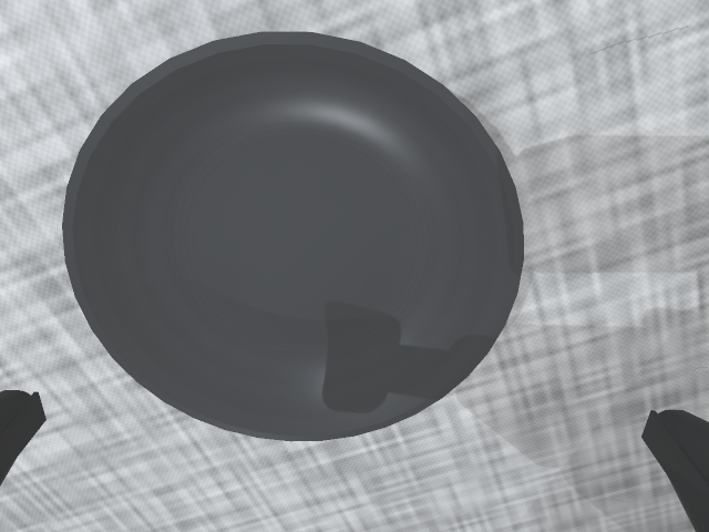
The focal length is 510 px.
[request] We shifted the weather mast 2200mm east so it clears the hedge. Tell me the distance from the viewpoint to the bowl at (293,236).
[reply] It's roughly 177mm from the lens.
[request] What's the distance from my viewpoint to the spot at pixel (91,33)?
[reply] I'd say 150mm.
